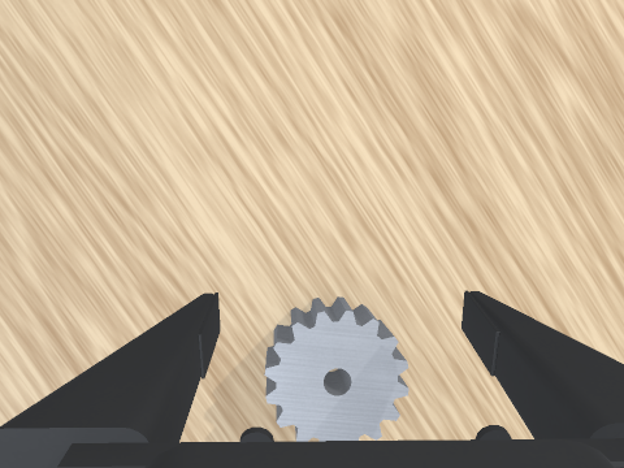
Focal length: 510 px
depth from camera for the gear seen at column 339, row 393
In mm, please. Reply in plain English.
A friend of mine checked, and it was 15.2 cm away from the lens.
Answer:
The stated value is 152 mm.
